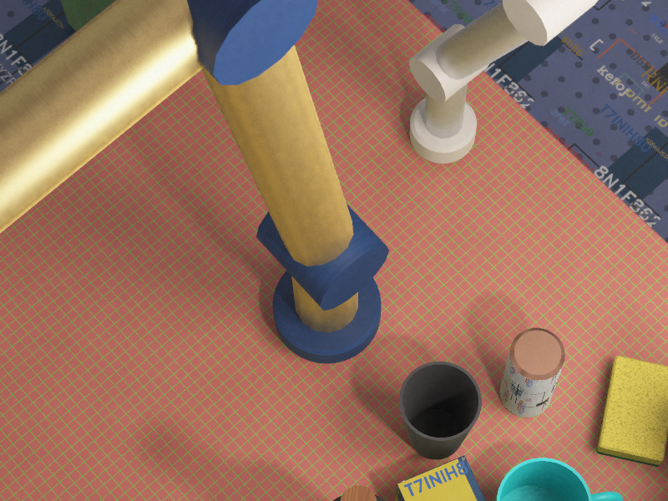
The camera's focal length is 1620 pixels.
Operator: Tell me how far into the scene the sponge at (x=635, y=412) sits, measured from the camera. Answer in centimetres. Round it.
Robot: 164 cm
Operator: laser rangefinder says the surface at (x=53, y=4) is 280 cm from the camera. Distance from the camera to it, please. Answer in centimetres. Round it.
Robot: 280 cm
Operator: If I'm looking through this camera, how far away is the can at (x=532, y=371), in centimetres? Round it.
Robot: 152 cm
